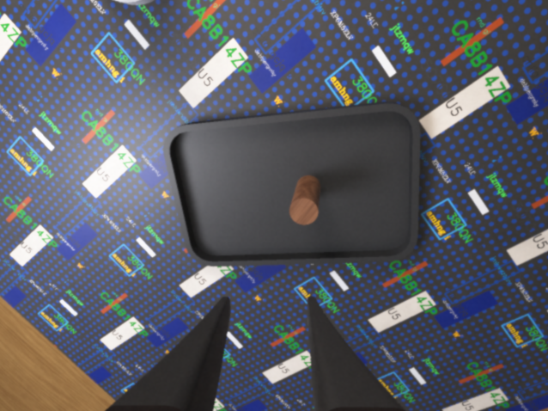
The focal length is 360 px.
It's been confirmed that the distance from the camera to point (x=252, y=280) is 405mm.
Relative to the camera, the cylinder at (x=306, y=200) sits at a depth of 289mm.
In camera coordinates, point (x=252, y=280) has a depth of 405mm.
